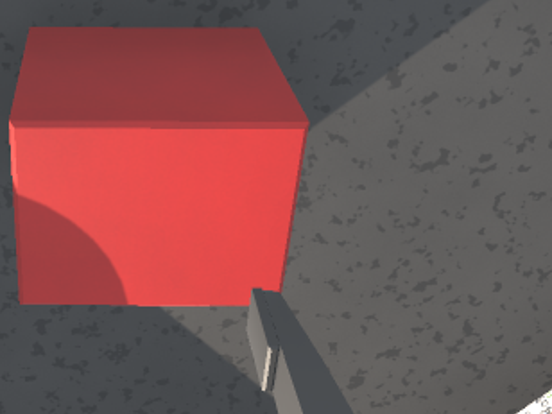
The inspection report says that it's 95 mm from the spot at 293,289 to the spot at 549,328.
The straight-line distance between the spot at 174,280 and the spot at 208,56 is 58 mm.
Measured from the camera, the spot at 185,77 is 183 mm away.
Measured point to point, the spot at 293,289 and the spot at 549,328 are 95 mm apart.
